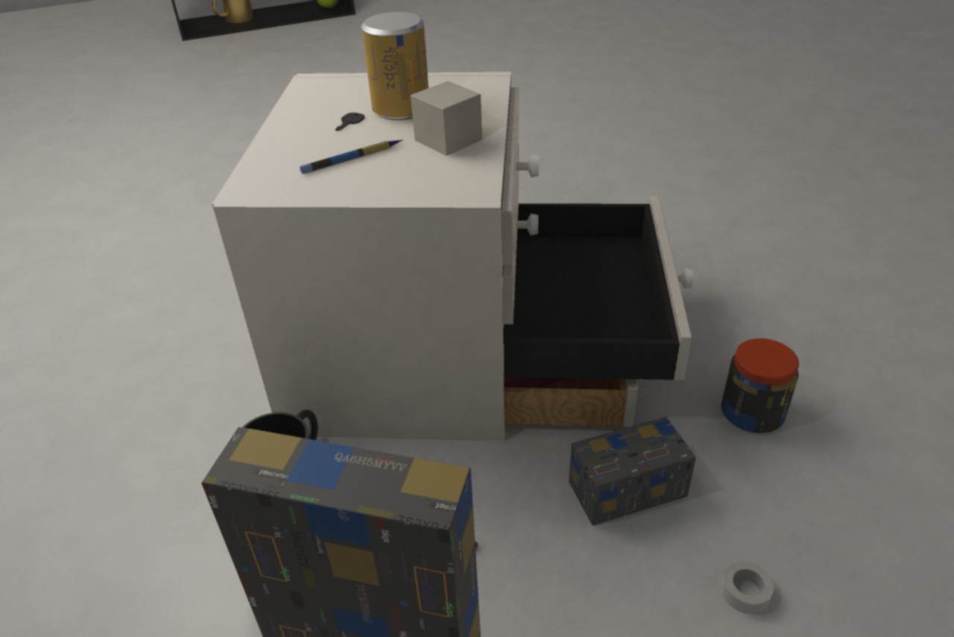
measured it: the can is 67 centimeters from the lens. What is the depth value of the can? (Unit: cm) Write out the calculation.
Depth = 67.0 cm (your figure)
So the depth is 67.0 cm.
